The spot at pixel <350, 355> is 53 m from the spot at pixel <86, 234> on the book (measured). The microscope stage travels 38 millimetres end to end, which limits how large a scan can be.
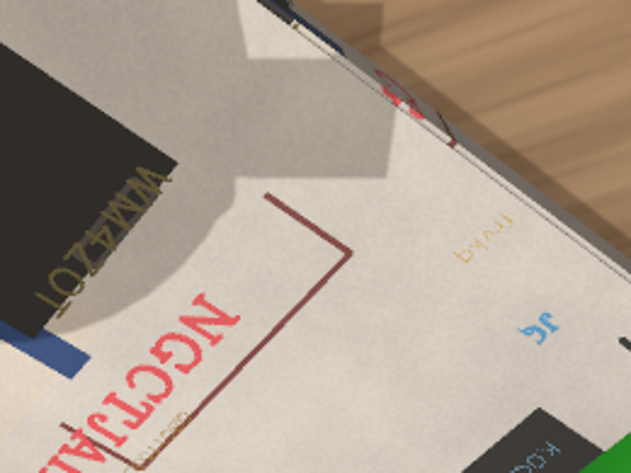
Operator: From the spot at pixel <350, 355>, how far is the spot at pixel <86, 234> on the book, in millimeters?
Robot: It looks closer to 53 millimetres, so I'd double-check that 53 m.
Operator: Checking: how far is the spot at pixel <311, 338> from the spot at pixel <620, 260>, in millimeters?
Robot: 55 millimetres.
